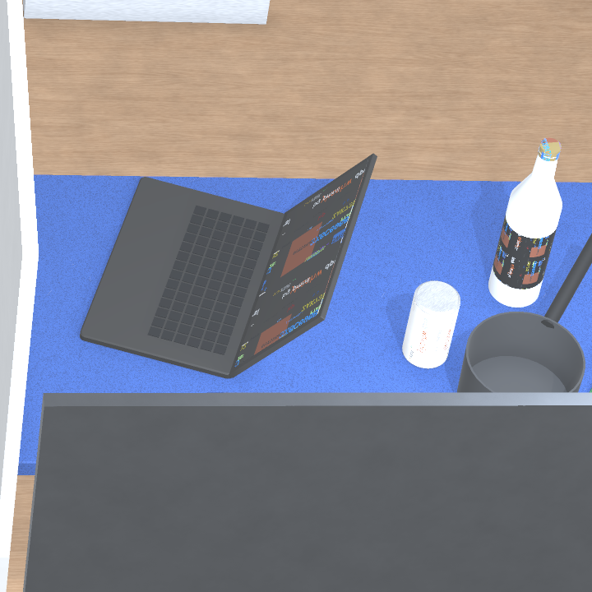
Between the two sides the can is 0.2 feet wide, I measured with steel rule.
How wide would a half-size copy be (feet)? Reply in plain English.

That comes to 0.1 feet.

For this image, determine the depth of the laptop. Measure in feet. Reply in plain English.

The camera is 14.5 feet from the laptop.

